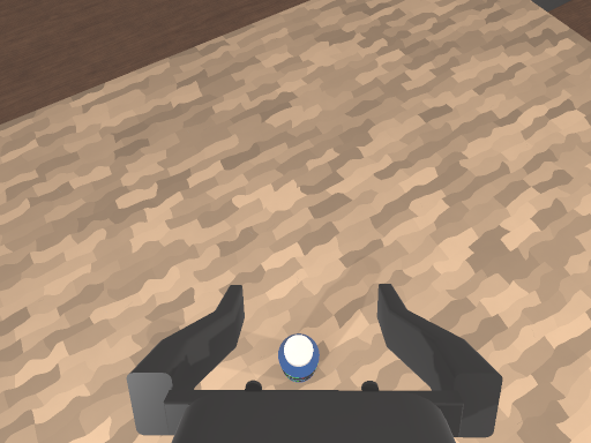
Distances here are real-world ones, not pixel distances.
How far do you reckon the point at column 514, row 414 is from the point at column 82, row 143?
My estimate is 76.6 centimeters.

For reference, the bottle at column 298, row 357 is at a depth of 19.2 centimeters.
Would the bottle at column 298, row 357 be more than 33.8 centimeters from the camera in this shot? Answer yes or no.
no

